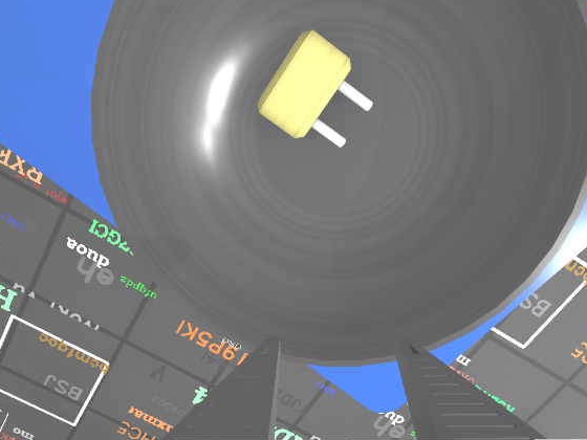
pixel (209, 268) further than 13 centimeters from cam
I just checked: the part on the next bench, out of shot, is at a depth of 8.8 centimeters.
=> Yes.
